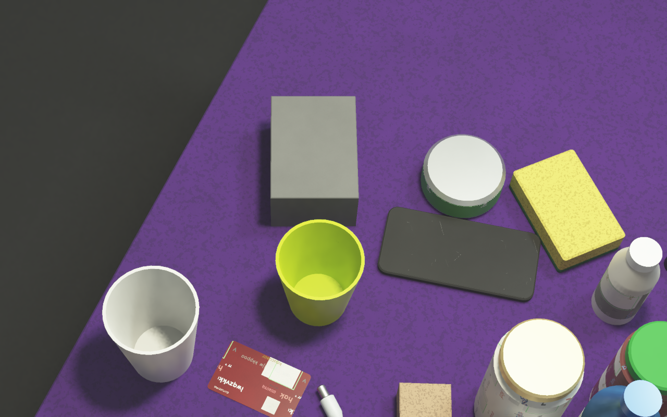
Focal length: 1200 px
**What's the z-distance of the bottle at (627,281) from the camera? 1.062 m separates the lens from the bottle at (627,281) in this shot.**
1.062 m.

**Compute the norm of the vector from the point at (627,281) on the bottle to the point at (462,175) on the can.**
Roughly 0.196 m.

